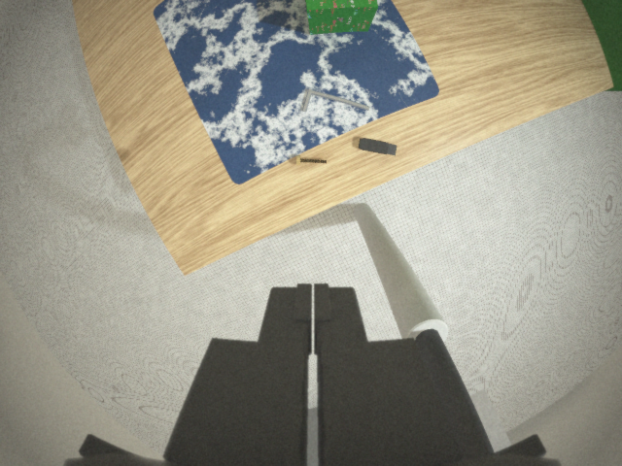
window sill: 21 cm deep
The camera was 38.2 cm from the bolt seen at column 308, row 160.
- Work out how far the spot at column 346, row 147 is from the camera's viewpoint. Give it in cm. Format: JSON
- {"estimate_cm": 38.4}
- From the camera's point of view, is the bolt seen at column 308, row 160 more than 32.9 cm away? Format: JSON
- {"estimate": true}
